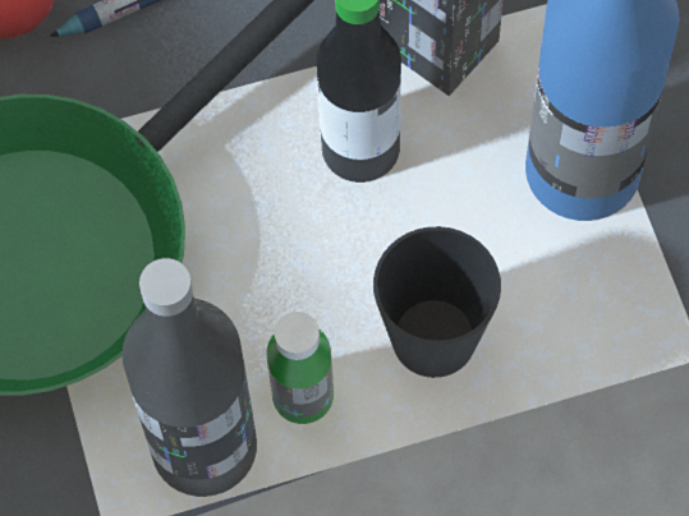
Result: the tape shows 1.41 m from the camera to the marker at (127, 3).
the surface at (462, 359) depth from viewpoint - 1.29 m
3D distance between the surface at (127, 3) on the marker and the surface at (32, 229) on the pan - 0.17 m
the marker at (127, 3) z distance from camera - 1.41 m
